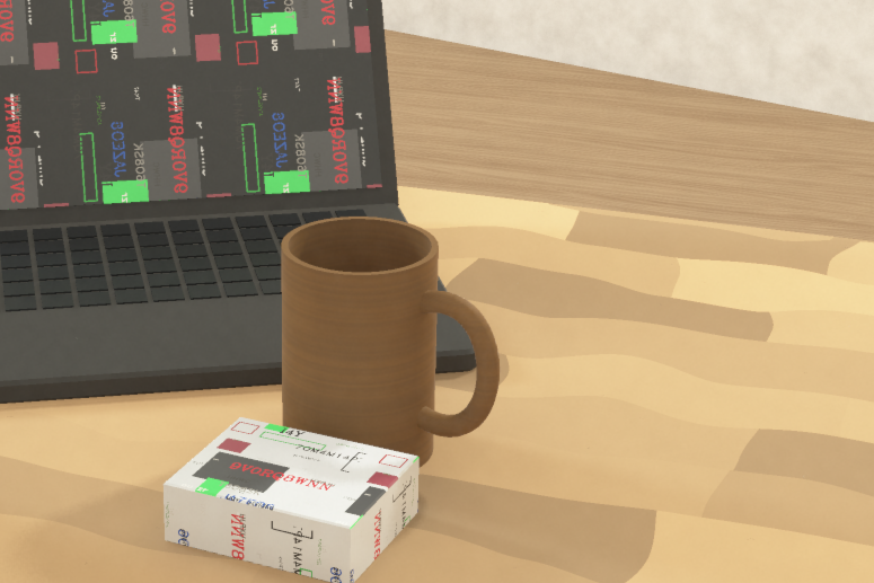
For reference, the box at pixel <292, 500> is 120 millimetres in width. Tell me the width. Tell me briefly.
In reality, the box at pixel <292, 500> is 120 millimetres wide.
